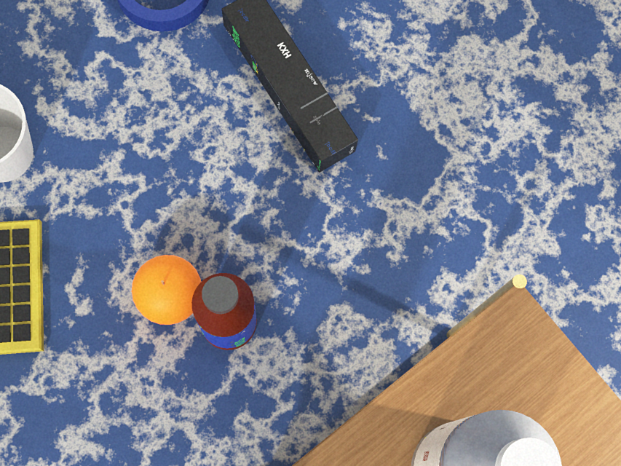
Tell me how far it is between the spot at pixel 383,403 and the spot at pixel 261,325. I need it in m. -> 0.31 metres
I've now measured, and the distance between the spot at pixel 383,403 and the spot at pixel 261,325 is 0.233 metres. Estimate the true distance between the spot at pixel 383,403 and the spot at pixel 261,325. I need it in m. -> 0.233 metres
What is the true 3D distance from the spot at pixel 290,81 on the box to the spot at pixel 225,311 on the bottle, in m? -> 0.213 metres
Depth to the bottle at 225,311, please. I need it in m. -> 0.615 metres
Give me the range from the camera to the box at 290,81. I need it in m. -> 0.746 metres
